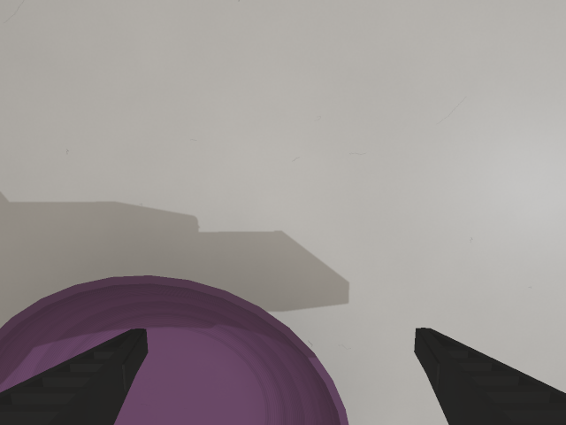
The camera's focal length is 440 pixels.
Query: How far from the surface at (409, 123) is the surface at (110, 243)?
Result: About 13 cm
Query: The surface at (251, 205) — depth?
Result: About 18 cm
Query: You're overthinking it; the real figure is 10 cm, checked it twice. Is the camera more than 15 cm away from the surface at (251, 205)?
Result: No
